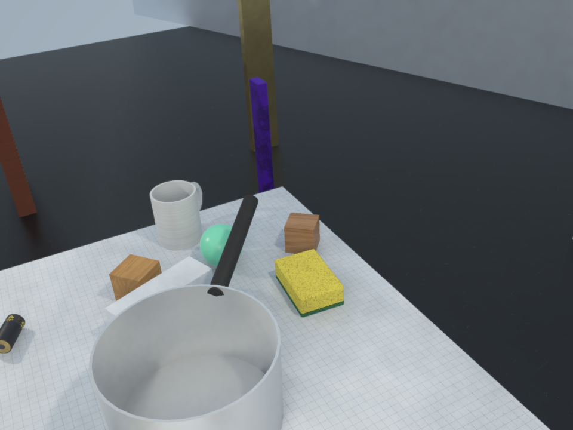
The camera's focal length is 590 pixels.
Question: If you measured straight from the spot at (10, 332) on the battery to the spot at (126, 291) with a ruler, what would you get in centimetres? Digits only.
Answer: 15.8

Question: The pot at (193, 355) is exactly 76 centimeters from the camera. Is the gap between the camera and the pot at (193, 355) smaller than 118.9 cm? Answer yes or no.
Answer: yes

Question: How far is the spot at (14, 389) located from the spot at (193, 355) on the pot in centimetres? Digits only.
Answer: 22.1

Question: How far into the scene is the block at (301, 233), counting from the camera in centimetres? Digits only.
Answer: 92.2

